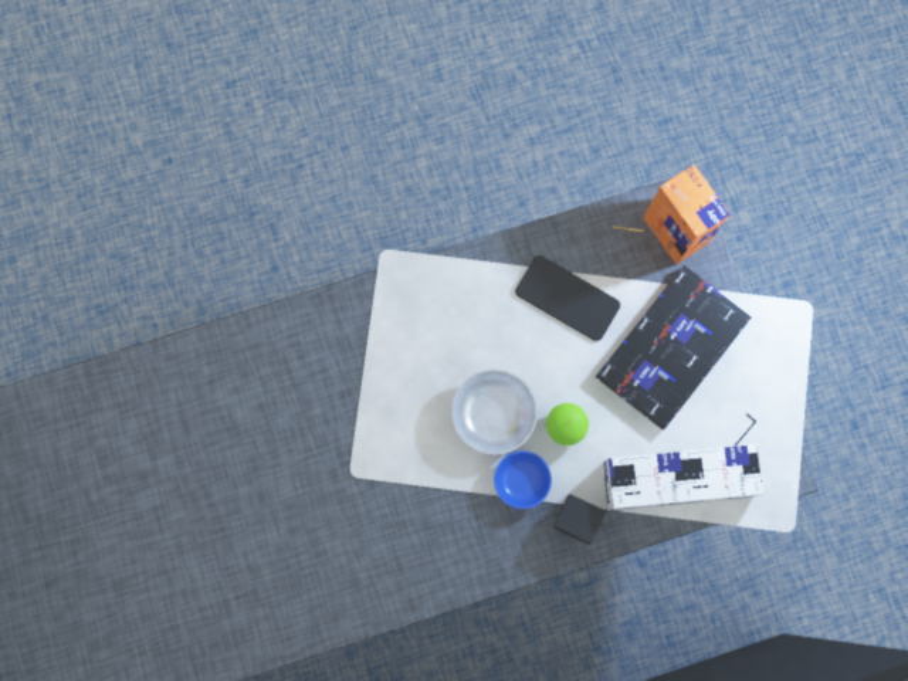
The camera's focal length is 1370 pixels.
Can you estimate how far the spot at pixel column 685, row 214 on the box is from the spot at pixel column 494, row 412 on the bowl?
About 0.41 m apart.
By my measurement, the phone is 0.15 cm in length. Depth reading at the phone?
Approximately 2.1 m.
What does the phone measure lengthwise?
Roughly 0.15 m. The 0.15 cm figure must have the wrong number or unit.
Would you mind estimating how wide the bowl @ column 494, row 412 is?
My estimate is 0.13 m.
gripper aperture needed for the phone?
It measures about 0.07 m.
